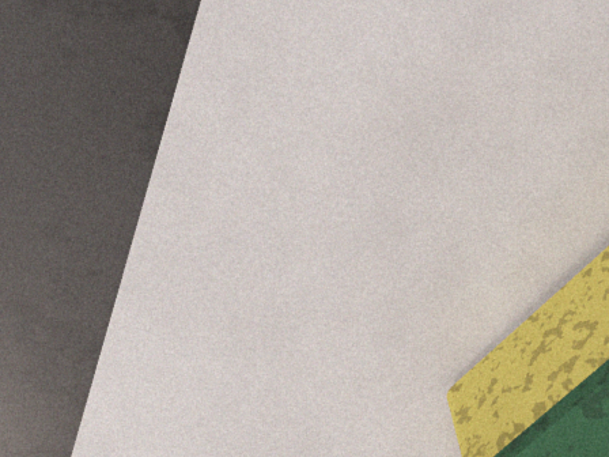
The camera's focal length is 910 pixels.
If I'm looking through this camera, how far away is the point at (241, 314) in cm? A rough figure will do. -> 18
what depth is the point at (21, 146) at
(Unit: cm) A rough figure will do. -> 17
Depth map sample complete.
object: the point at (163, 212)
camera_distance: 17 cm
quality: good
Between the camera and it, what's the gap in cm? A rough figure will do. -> 17
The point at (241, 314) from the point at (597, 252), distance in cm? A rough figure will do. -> 7
